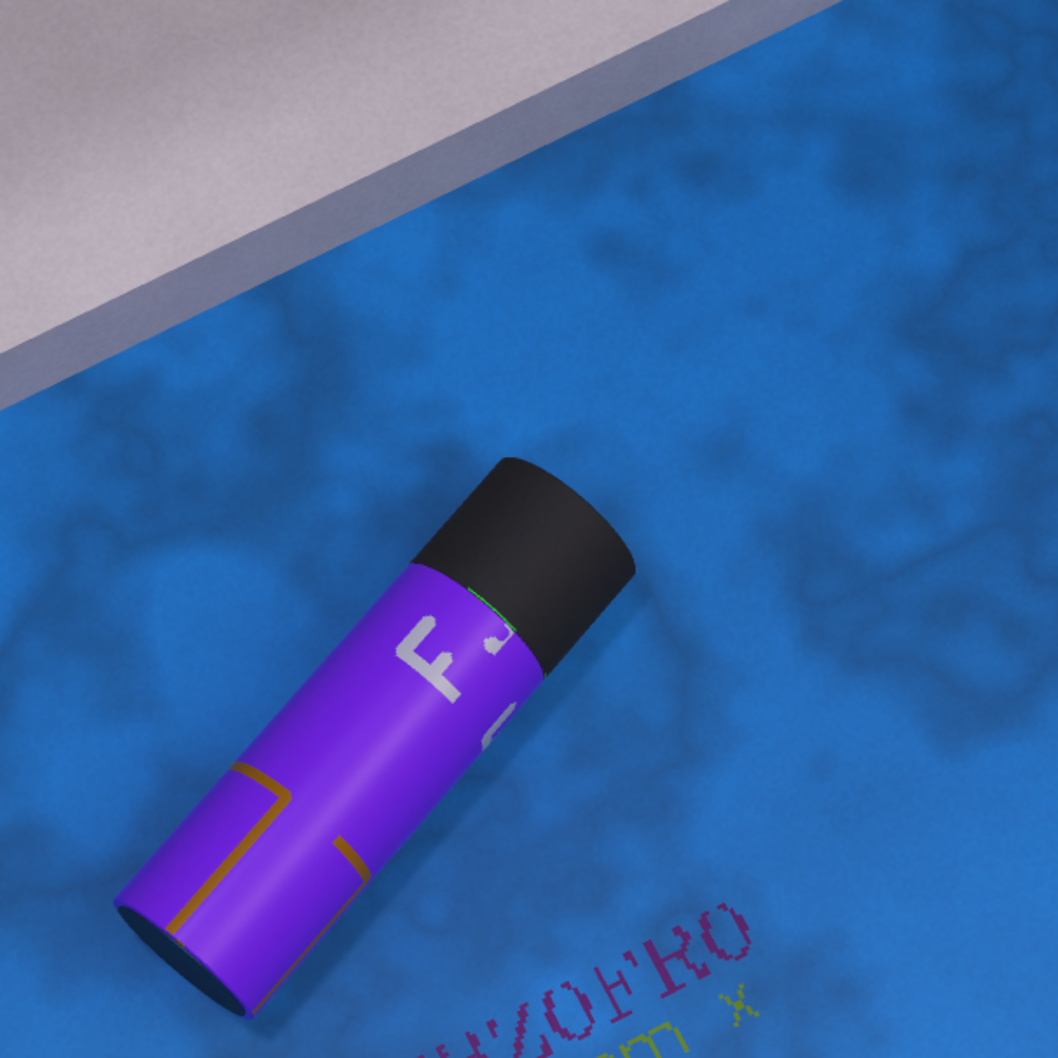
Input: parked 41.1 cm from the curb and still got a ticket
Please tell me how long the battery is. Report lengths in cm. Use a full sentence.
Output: The longest visible dimension of the battery is 7.1 cm.
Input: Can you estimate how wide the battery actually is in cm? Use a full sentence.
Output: In reality, the battery is 2 cm wide.
